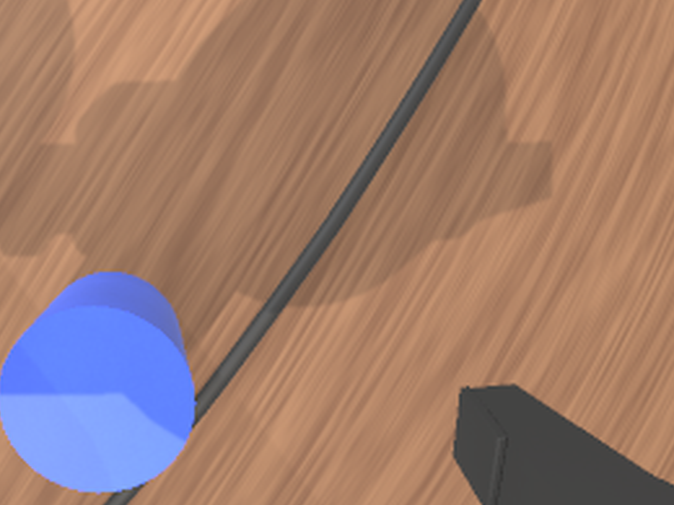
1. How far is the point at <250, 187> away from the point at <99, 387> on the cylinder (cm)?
7.3
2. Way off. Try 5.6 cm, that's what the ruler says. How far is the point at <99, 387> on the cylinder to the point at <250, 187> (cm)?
5.6
